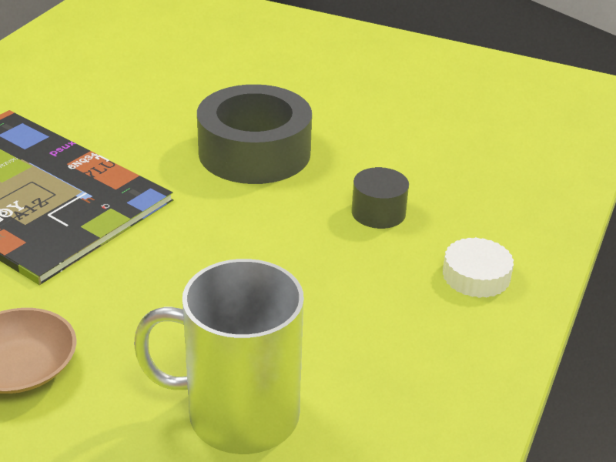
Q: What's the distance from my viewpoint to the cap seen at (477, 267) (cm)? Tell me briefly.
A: About 85.4 cm from the camera.
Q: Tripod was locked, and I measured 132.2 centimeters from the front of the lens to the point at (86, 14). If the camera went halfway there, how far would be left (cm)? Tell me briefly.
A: It works out to 66.1 cm.
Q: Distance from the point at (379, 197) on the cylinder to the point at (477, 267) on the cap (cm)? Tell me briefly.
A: 11.8 cm
